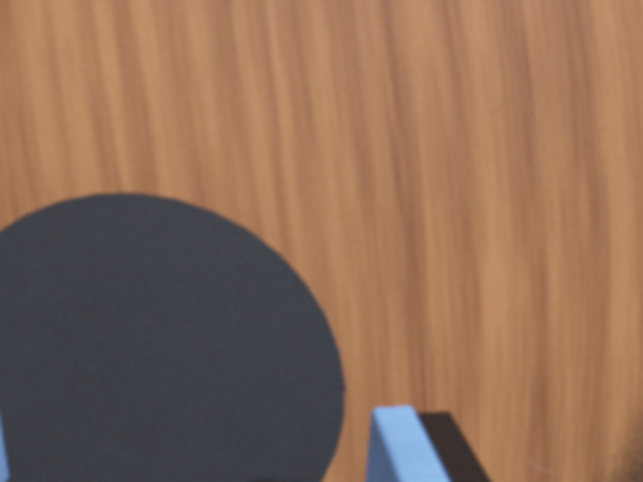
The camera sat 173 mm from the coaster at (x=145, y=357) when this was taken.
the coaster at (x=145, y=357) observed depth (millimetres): 173
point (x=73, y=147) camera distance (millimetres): 163
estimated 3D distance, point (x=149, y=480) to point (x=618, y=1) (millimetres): 197
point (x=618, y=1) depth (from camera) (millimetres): 179
